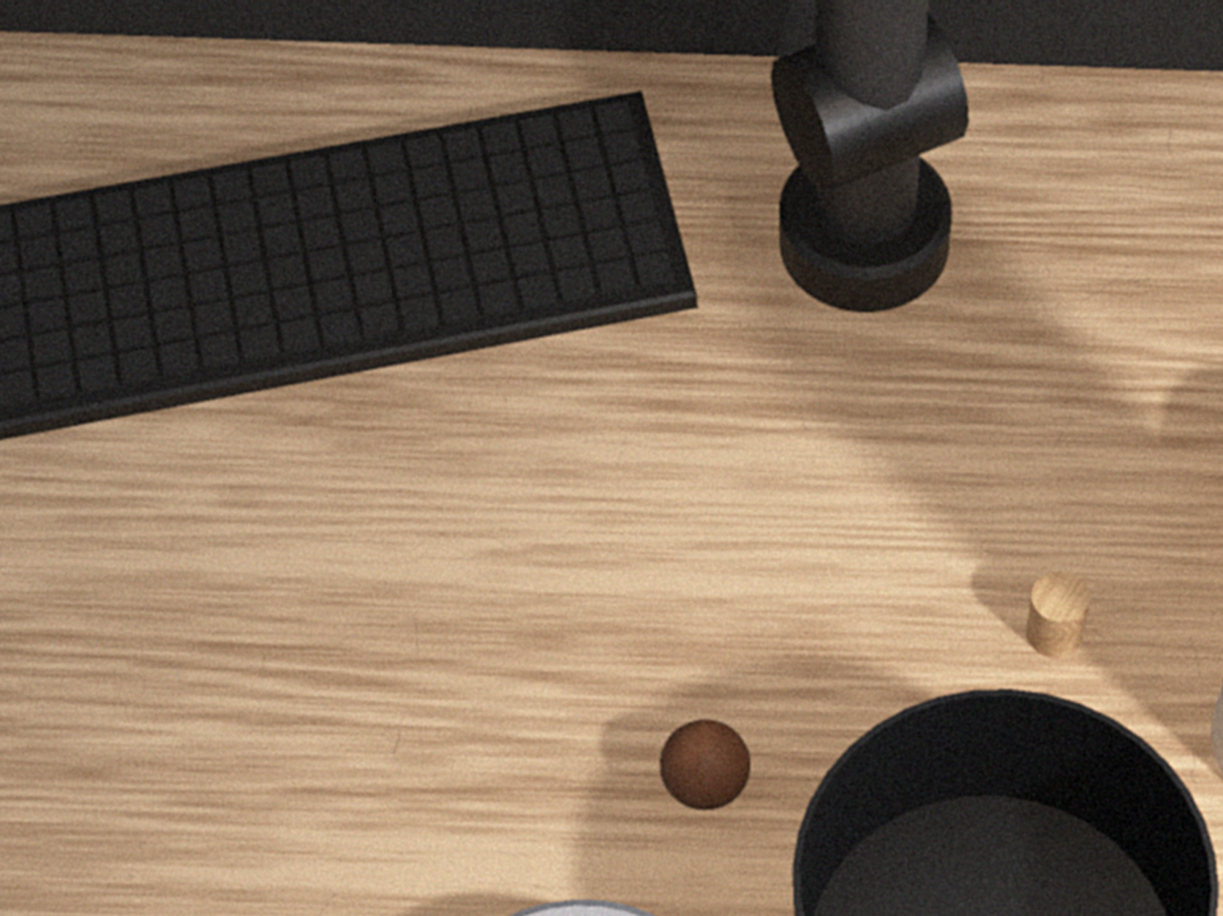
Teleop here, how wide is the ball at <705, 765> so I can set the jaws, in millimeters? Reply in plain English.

The ball at <705, 765> has a width of 39 mm.

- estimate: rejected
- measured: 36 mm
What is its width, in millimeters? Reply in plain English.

The true width of the ball at <705, 765> is 36 mm.

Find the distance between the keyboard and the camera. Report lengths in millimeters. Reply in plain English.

Along the camera's viewing axis, the keyboard is 1224 mm out.

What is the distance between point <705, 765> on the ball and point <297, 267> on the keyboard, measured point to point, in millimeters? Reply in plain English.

The Euclidean distance from point <705, 765> on the ball to point <297, 267> on the keyboard measures 318 mm.

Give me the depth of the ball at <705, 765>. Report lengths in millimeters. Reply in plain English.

Along the camera's viewing axis, the ball at <705, 765> is 1091 mm out.

